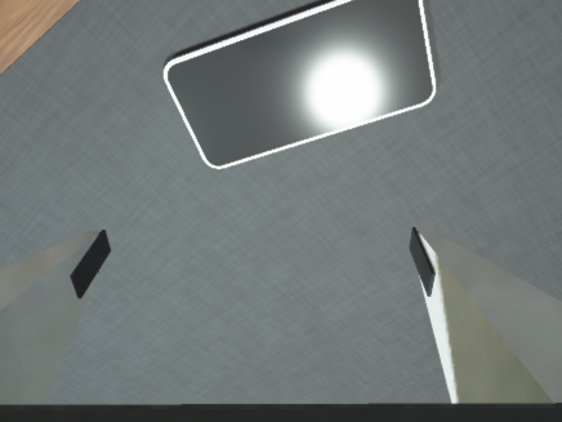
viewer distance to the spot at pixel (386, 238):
29.8 cm
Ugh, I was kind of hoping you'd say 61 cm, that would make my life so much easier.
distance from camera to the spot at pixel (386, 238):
29.8 cm
